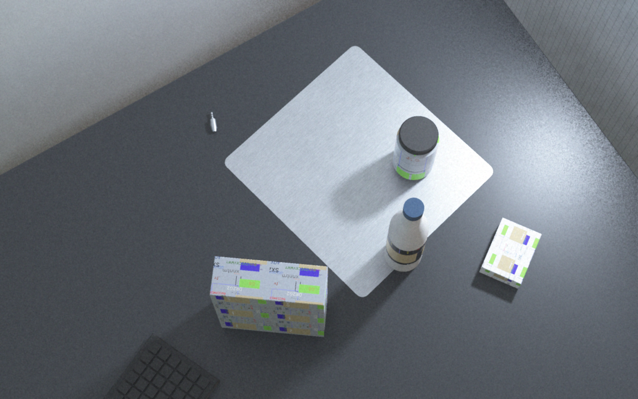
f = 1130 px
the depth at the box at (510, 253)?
1.8m
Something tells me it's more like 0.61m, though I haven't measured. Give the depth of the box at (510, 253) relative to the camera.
1.8m
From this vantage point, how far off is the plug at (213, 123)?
1.89m
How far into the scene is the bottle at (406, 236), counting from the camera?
1.67m
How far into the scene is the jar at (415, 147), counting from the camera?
1.75m
